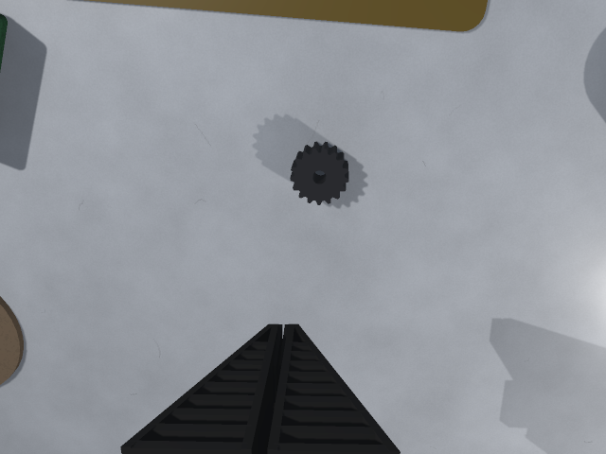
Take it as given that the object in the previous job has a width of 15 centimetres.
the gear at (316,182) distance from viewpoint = 24 centimetres
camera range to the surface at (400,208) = 26 centimetres
